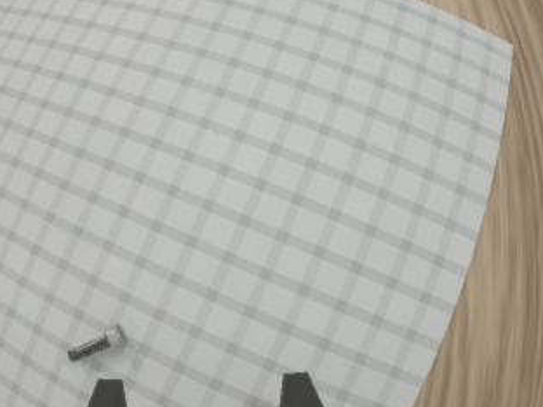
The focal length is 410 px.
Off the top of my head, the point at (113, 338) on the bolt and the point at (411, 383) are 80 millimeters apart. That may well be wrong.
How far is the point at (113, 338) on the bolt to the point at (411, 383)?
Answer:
109 millimeters
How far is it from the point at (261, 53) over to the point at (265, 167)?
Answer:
50 millimeters
